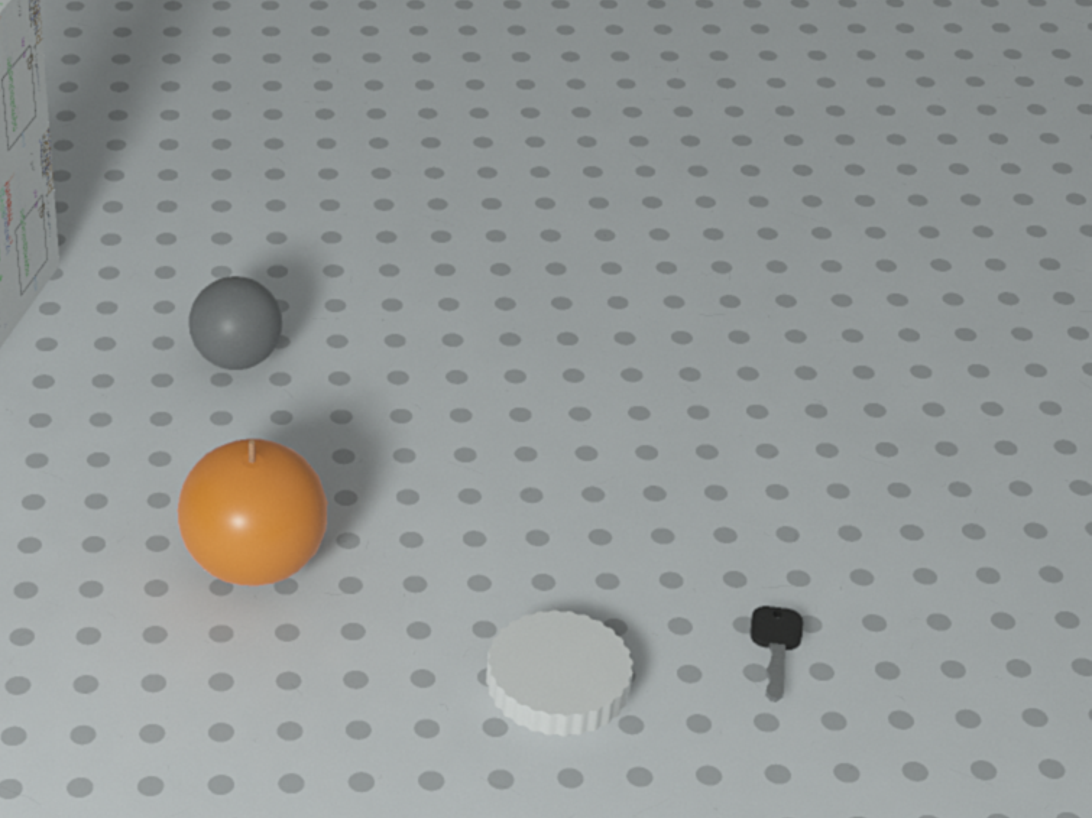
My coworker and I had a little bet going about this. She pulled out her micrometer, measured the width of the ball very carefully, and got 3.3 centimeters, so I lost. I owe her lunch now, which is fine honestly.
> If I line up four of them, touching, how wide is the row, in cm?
13.2 centimeters
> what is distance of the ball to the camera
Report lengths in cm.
89.8 centimeters
